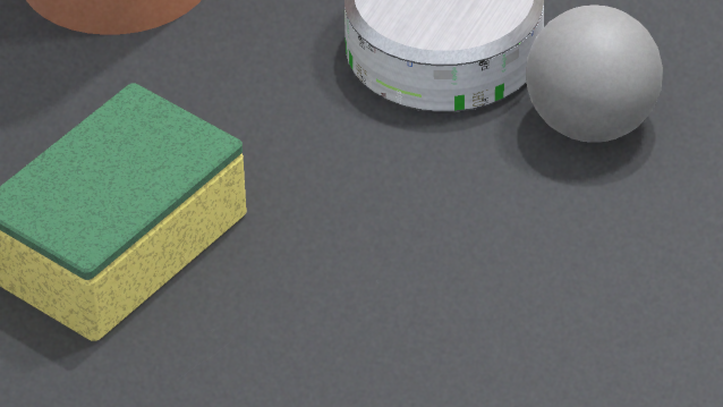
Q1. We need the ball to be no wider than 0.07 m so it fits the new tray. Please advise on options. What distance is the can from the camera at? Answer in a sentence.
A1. Along the camera's viewing axis, the can is 1.33 m out.

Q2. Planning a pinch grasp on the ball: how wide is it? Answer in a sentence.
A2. The physical width of the ball comes out to 0.06 m.

